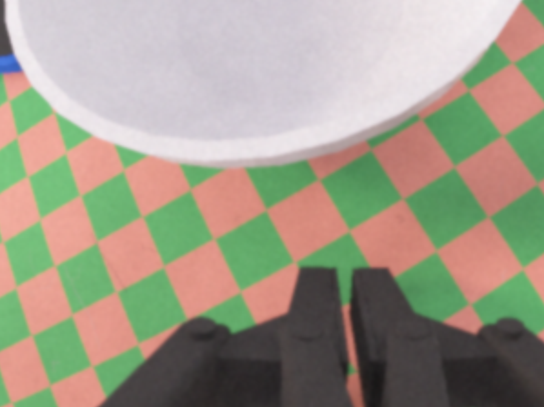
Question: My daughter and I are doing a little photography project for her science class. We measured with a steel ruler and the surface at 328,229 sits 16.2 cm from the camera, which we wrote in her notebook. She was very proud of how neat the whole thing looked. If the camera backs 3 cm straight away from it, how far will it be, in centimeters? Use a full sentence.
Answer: It works out to 19.2 cm.

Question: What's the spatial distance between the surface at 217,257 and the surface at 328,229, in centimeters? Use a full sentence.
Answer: Taking depth into account, the surface at 217,257 and the surface at 328,229 are 3.5 cm apart.

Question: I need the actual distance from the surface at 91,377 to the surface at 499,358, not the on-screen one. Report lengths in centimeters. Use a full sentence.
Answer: From the surface at 91,377 to the surface at 499,358 it is 12.4 cm.

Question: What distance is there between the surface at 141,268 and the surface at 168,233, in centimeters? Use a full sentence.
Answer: Taking depth into account, the surface at 141,268 and the surface at 168,233 are 1.4 cm apart.

